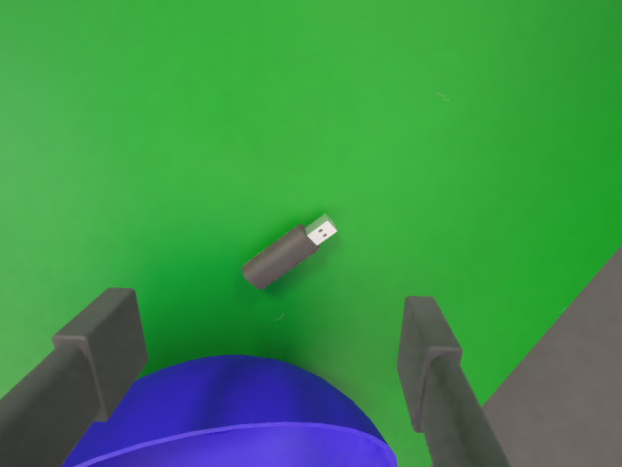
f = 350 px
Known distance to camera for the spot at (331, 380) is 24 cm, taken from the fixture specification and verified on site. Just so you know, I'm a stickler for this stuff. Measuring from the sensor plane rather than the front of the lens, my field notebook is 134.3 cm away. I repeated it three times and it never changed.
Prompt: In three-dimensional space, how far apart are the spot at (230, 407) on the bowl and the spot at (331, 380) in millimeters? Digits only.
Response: 124

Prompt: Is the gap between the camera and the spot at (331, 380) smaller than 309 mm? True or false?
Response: true

